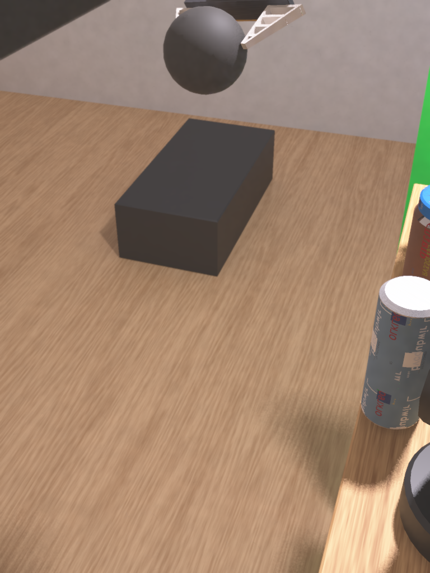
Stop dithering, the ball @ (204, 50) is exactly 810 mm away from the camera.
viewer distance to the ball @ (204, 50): 810 mm
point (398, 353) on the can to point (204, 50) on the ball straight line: 387 mm
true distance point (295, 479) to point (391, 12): 2574 mm
